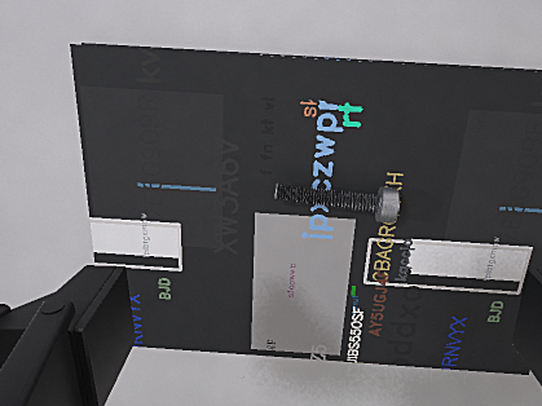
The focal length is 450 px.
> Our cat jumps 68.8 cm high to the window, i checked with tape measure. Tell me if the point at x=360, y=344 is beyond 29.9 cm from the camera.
no
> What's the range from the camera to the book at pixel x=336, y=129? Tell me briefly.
The depth of the book at pixel x=336, y=129 is 18.9 cm.
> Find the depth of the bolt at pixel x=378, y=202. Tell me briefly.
The bolt at pixel x=378, y=202 has a depth from the camera of 19 cm.
